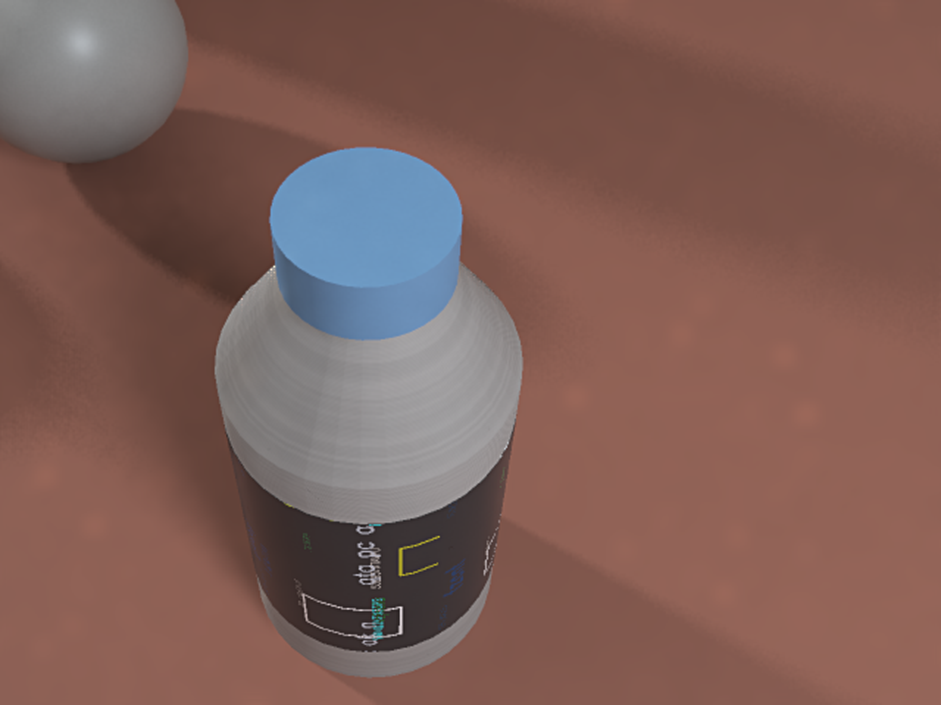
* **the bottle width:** 5.3 cm
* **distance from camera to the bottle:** 18.9 cm
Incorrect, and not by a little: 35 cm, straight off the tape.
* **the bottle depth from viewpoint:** 35 cm
